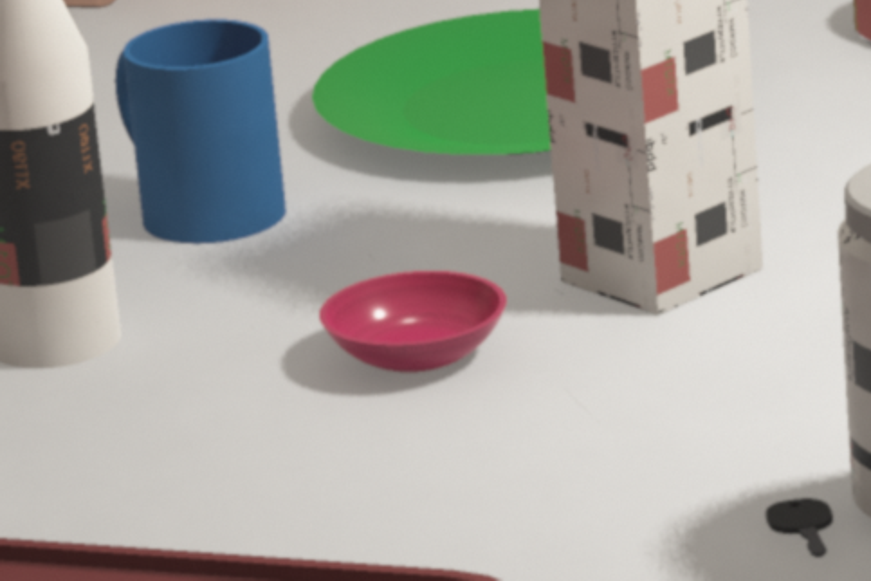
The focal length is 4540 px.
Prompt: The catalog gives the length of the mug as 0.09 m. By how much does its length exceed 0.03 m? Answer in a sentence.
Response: That comes to 0.06 m.

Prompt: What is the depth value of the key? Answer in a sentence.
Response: The camera is separated from the key by 1.47 m.

